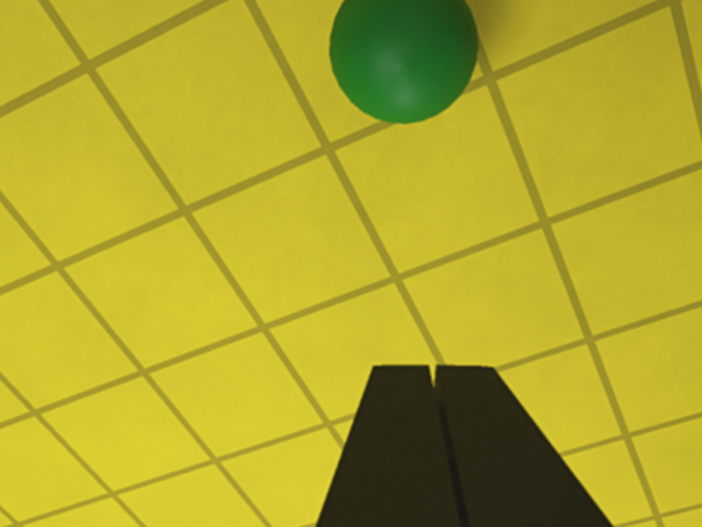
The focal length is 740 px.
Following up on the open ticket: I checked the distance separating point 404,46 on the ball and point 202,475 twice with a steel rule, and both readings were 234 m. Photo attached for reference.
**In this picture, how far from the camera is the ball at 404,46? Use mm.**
Around 194 mm.

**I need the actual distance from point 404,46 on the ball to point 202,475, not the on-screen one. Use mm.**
234 m can't be right. It looks like about 234 mm.

